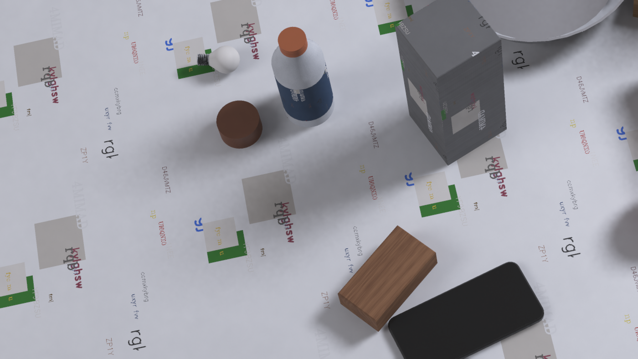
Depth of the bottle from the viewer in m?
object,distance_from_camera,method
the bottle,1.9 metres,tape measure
1.9 metres
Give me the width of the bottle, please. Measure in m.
approximately 0.06 metres
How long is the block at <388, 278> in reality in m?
approximately 0.1 metres
